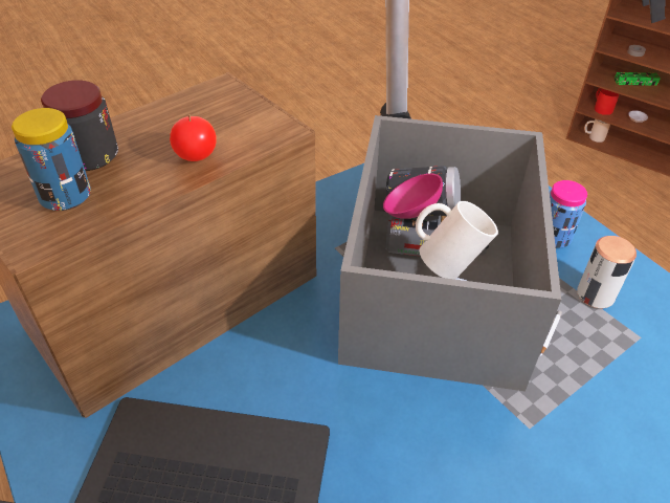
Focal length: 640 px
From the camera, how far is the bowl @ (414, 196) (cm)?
~109.8 centimeters
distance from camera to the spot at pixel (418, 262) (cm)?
~121.1 centimeters
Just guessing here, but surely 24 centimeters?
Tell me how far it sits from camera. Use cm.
~121.1 centimeters
